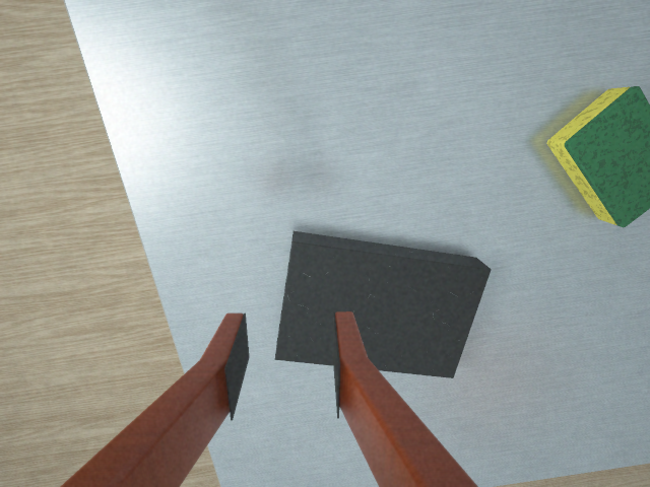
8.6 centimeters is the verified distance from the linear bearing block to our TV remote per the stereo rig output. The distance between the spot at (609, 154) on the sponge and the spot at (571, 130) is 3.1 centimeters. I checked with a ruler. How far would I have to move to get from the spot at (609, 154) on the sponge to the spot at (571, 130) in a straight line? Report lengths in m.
0.031 m.

